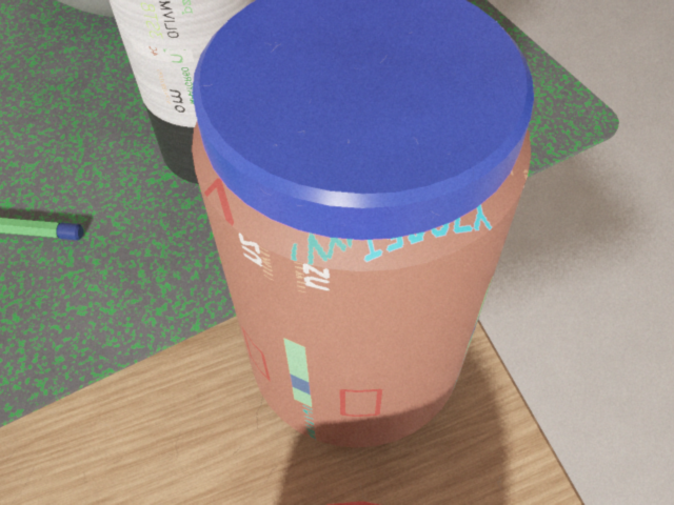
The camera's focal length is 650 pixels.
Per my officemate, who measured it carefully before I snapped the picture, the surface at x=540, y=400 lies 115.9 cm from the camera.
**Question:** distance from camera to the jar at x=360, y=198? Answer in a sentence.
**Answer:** It's 12.9 cm away.

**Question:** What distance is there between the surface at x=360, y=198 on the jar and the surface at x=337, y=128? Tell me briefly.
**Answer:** Straight line: 1.9 cm.

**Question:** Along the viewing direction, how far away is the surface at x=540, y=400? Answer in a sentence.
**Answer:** That's given as 115.9 cm.

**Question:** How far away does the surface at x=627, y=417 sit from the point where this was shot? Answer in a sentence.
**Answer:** The depth is 113.9 cm.

